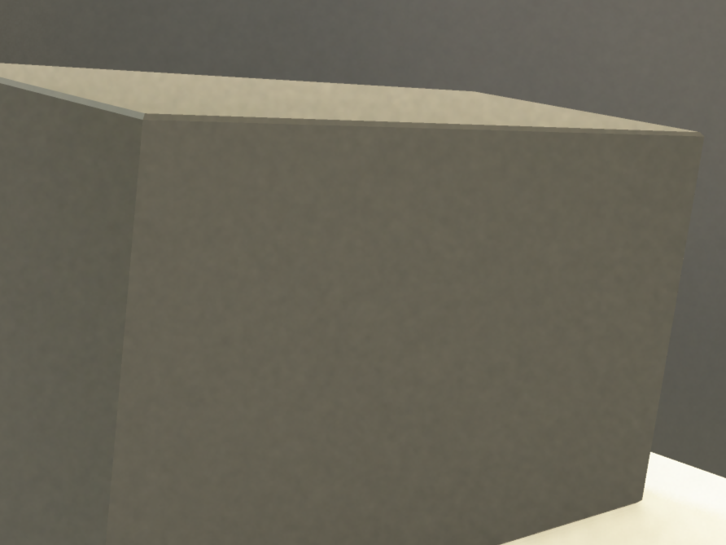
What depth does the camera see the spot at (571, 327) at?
26.9 centimeters
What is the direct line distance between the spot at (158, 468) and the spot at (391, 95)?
11 centimeters
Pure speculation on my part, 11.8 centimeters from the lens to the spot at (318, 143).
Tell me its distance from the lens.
21 centimeters
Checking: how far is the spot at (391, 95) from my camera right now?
28.2 centimeters
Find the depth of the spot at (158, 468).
20.3 centimeters
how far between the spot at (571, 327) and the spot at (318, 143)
8.3 centimeters
